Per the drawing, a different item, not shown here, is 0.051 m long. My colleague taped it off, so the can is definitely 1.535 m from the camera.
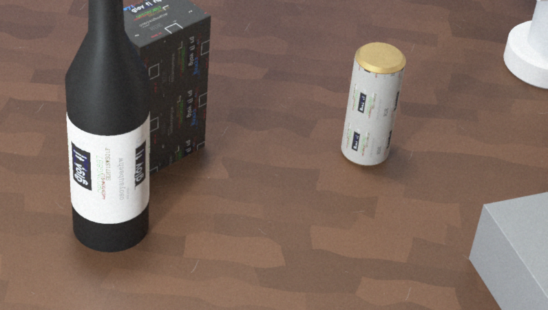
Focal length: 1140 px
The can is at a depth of 1.535 m.
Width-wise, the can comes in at 0.067 m.
